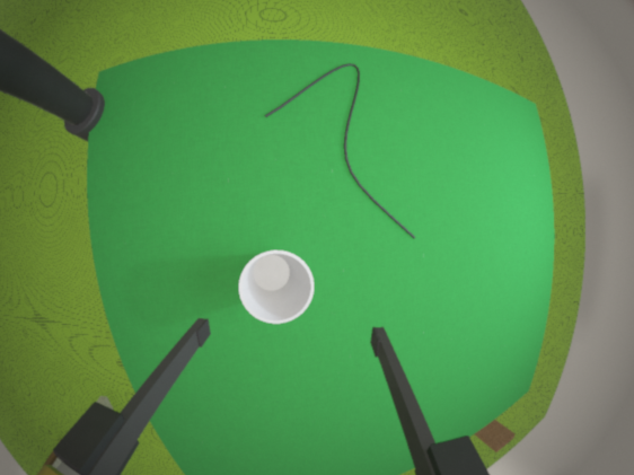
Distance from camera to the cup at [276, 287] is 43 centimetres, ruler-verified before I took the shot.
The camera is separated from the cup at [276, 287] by 43 centimetres.
